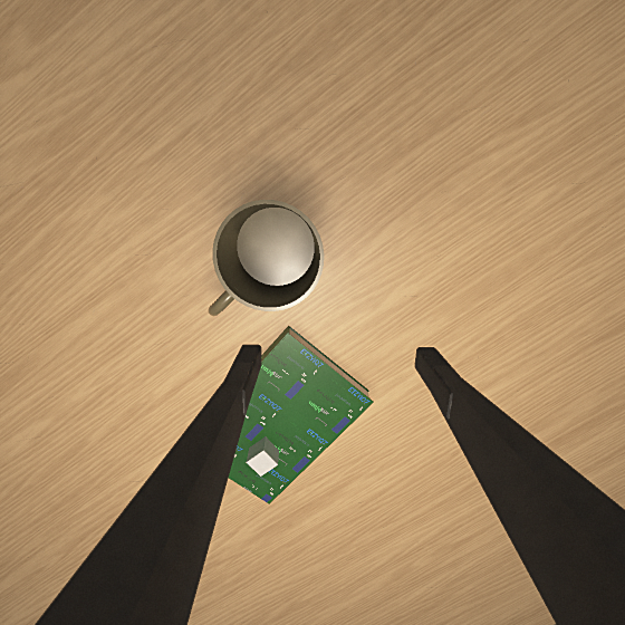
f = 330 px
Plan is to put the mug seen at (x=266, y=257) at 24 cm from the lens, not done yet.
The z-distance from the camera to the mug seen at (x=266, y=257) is 33 cm.
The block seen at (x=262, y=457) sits 35 cm from the camera.
